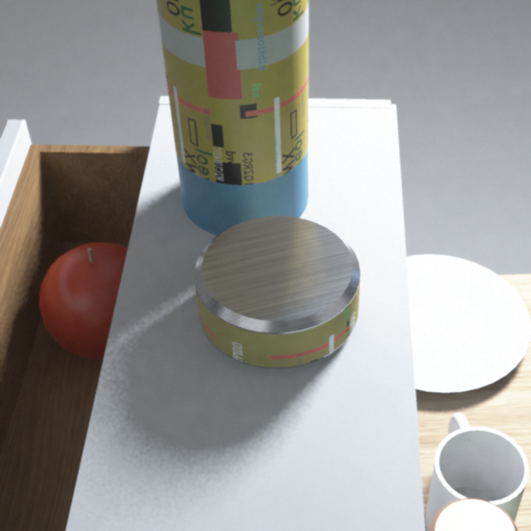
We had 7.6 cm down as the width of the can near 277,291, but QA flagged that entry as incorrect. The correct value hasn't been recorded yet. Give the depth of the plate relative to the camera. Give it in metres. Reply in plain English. Relative to the camera, the plate sits at a depth of 0.992 m.
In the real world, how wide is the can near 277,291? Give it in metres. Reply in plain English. The physical width of the can near 277,291 comes out to 0.081 m.
